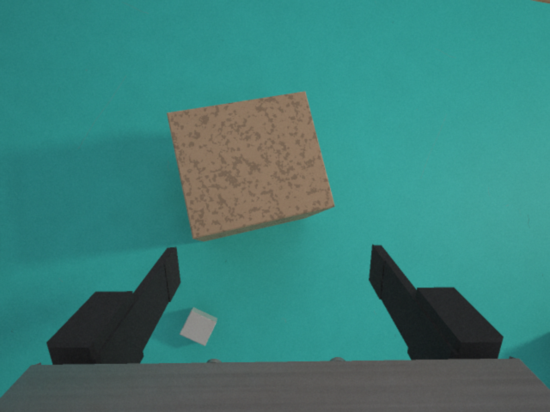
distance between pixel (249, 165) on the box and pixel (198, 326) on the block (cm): 13.3
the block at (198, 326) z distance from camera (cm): 23.7
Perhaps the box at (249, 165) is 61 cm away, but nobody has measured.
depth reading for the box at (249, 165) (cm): 19.2
